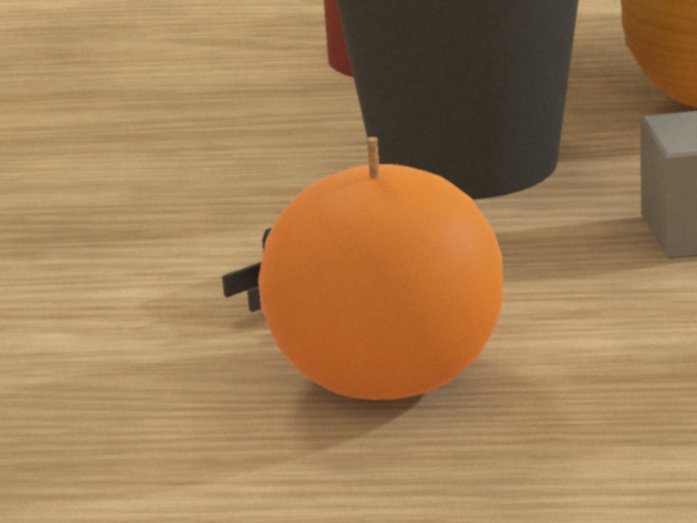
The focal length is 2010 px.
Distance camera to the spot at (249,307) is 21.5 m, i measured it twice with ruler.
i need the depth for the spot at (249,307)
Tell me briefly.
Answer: That 21.5 m doesn't fit this picture. I'd estimate 21.5 inches.
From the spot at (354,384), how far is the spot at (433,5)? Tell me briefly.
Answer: Straight line: 5.7 inches.
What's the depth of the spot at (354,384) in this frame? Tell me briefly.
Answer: About 19.3 inches from the camera.
